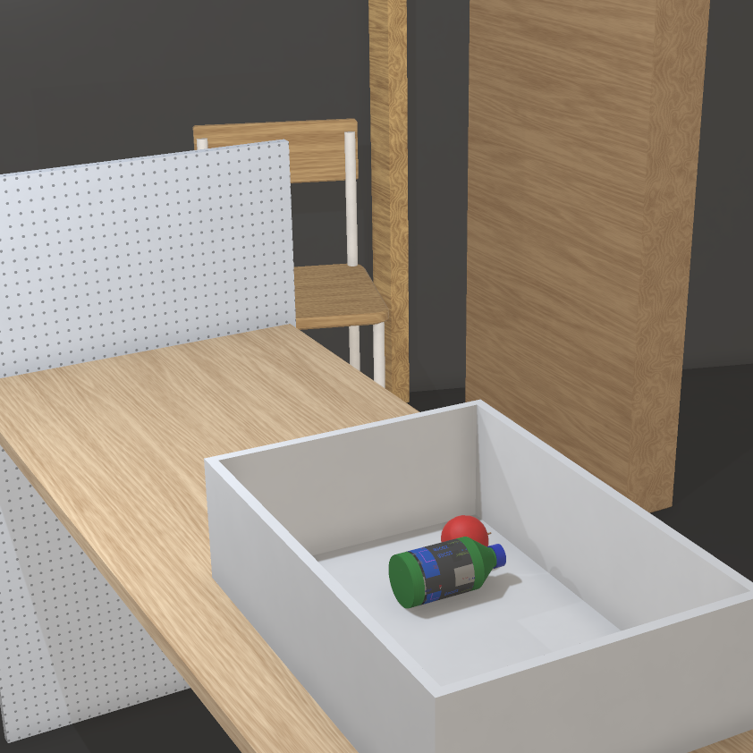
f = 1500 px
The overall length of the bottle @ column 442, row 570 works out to 0.15 metres.
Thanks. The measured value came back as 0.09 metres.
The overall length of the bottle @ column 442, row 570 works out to 0.09 metres.
